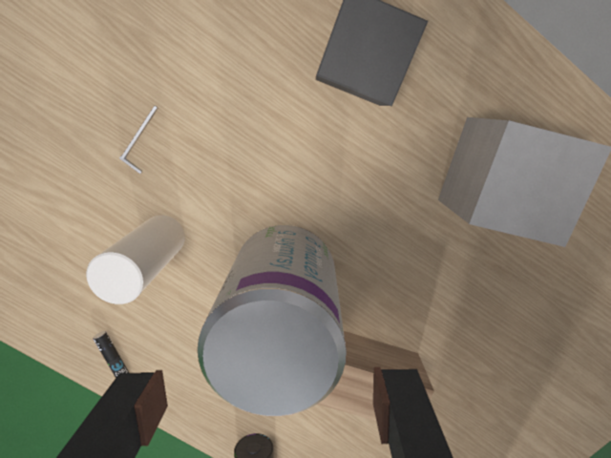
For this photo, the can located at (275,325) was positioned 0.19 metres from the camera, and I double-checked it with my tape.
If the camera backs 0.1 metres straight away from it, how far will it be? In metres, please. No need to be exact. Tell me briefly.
That would be 0.29 metres.
